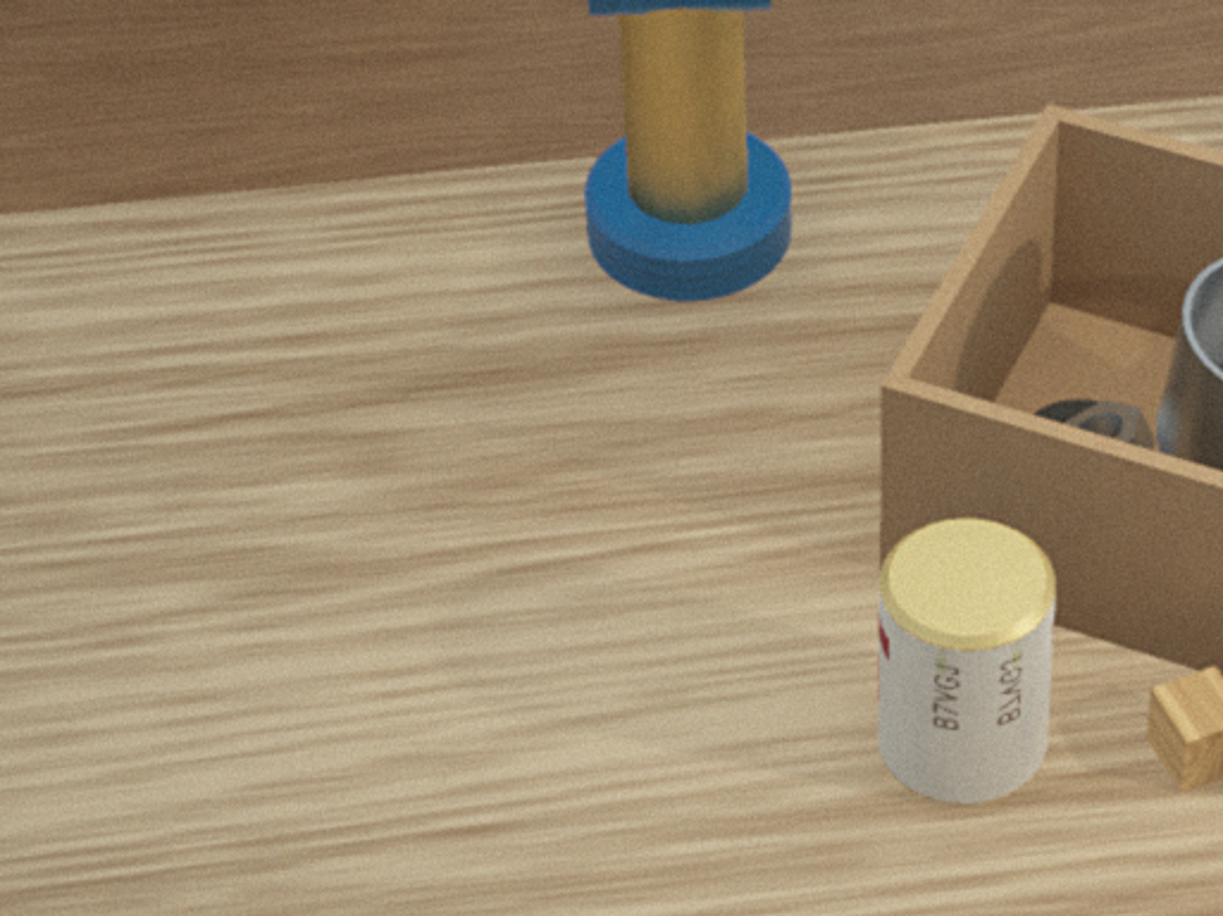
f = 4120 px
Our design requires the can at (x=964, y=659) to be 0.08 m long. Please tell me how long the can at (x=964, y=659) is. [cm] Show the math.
Depth ≈ 176.1 cm
Edges: (964, 803), (969, 521)
Size in the image = √((969 - 964)² + (803 - 521)²) = 282 px
True size = depth · size in the image / focal length = 176.1 · 282 / 4120 = 12.1 cm
